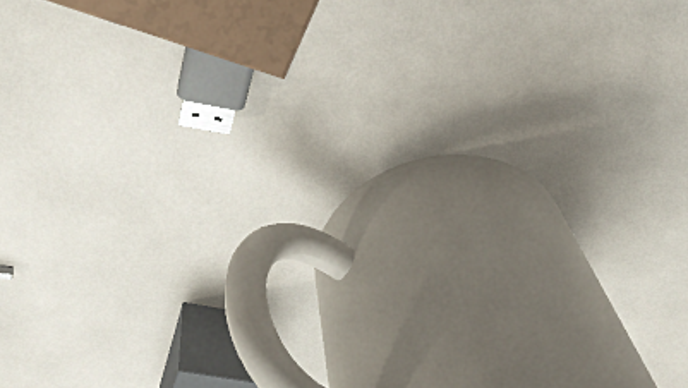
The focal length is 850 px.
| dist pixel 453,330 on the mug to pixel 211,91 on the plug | 9 cm |
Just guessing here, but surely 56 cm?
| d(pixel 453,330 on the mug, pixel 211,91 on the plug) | 9 cm |
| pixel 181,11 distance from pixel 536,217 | 14 cm |
